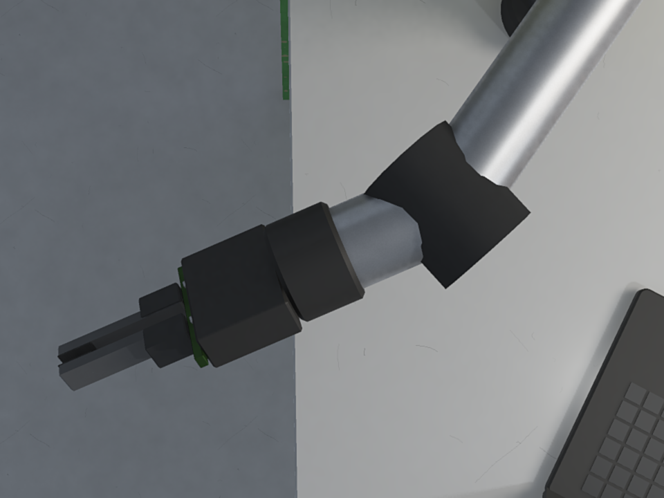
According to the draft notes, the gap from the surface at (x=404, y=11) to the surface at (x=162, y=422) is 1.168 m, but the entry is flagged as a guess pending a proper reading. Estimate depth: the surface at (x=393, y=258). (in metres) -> Roughly 0.624 m.
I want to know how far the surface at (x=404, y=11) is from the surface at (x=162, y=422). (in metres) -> Roughly 0.932 m.
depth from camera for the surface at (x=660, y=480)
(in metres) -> It's roughly 0.921 m from the lens.
